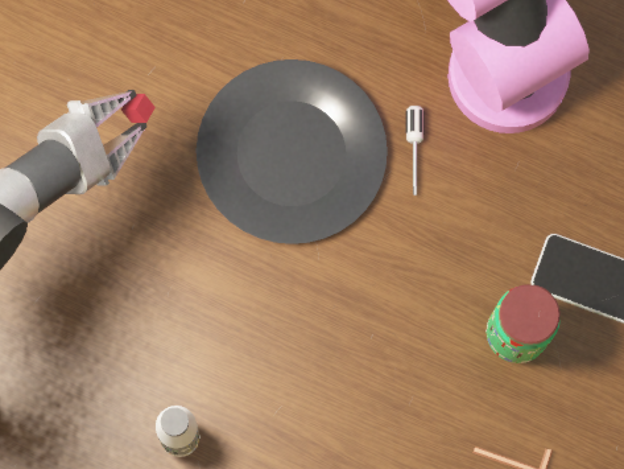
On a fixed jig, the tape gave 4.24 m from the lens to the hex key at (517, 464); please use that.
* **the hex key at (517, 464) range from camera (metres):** 4.24
